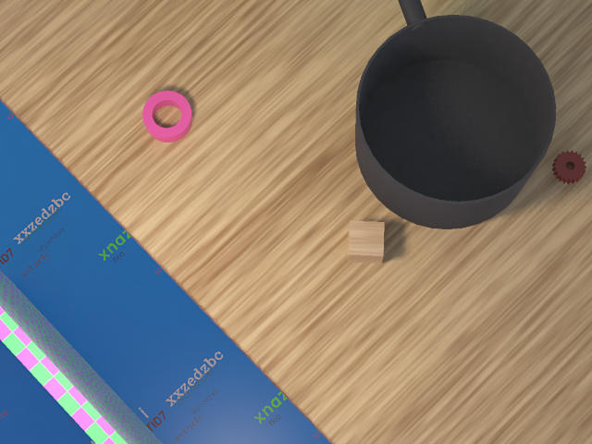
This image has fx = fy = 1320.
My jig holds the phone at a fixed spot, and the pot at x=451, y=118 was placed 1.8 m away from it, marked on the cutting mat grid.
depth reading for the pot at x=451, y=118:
1.8 m
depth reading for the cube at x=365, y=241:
1.72 m
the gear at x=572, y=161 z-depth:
1.77 m
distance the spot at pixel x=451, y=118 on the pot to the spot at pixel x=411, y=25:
0.17 m
